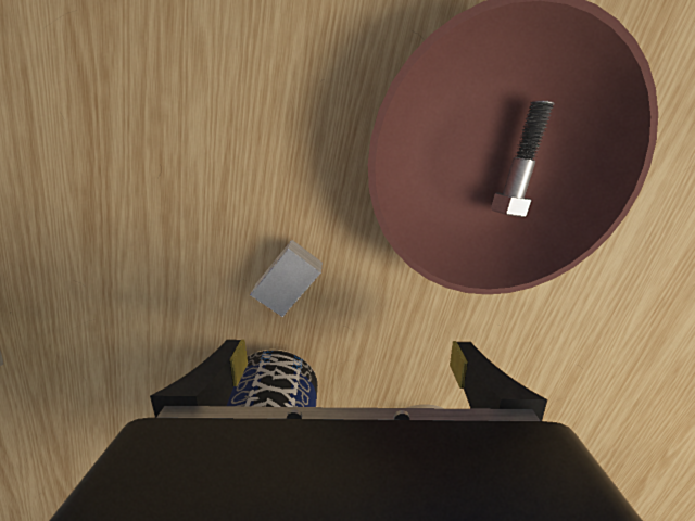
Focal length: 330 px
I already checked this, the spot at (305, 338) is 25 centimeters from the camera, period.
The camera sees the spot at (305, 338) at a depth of 25 centimeters.
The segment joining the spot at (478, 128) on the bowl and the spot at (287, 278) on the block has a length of 14.8 centimeters.
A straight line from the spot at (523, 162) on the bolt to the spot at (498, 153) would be 1.9 centimeters long.
